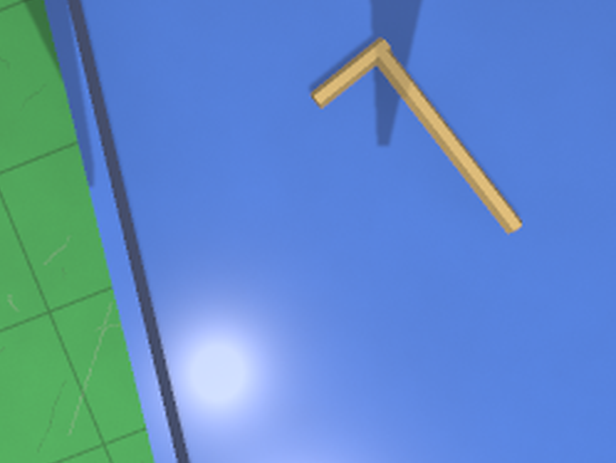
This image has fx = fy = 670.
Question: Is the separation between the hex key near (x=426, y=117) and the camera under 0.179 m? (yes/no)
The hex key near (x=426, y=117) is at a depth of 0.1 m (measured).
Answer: yes

